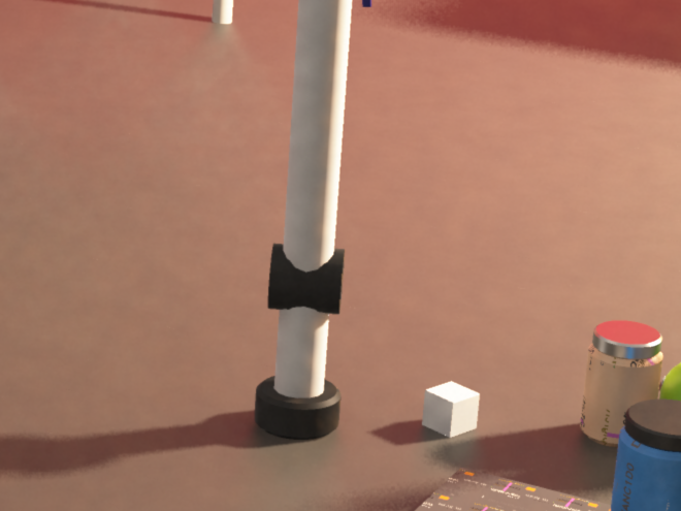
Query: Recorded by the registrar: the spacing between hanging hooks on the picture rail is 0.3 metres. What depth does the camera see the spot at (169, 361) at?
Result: It's roughly 2.4 metres from the lens.
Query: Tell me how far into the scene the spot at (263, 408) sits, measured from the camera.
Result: It's 2.2 metres away.
